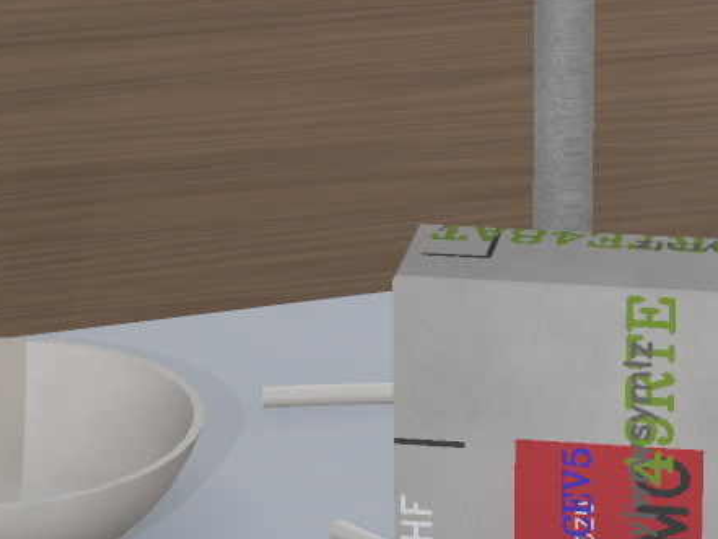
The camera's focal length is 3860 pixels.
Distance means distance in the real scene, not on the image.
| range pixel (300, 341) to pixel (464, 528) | 14.9 inches |
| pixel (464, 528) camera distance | 36.5 inches |
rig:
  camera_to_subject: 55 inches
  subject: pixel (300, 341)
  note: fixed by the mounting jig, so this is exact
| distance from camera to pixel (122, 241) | 60 inches |
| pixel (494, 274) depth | 38.4 inches |
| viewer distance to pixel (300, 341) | 55 inches |
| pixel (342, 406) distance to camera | 52.7 inches |
